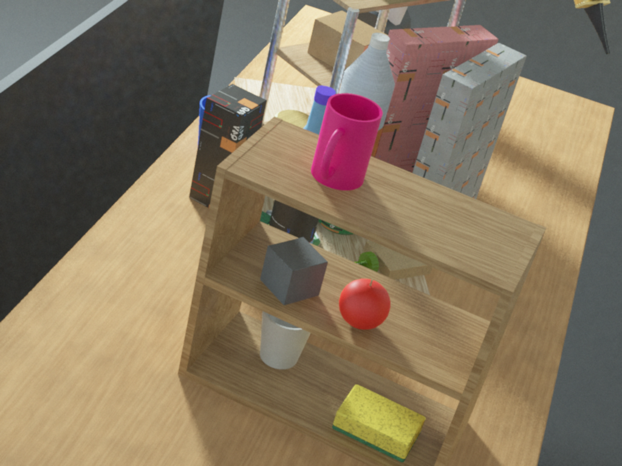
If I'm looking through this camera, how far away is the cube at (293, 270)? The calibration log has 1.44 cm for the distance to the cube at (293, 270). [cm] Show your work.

1.44 cm can't be right, so I'll go by the picture.
Real size ≈ 9.4 cm
Endpoints: (260, 279), (327, 262)
Size in pixels = √((327 − 260)² + (279 − 262)²) = 69 px
Focal length ≈ 1120 px
Depth = focal length × real size / size in pixels = 1120 × 9.4 / 69 = 152.6 cm
